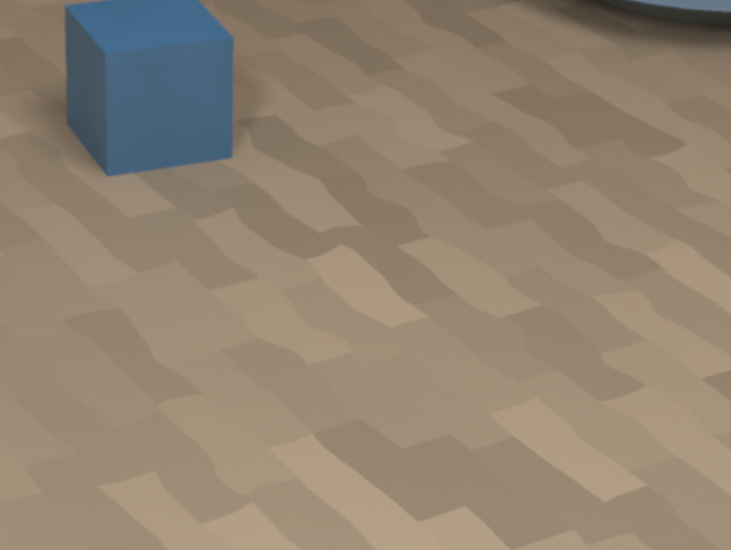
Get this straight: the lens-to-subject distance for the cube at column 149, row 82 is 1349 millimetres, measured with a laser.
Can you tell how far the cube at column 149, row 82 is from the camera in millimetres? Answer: 1349 millimetres
